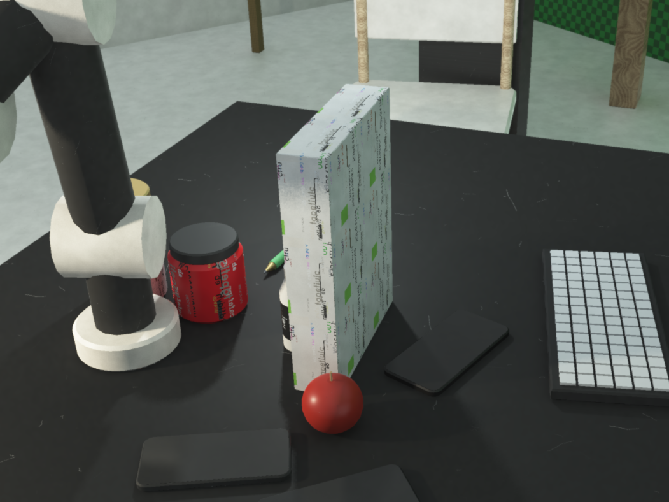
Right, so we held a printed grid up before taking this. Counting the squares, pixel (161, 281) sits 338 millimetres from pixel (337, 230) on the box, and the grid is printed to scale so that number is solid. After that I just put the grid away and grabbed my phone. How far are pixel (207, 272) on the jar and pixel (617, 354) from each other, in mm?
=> 468 millimetres.
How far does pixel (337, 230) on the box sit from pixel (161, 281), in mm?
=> 338 millimetres.
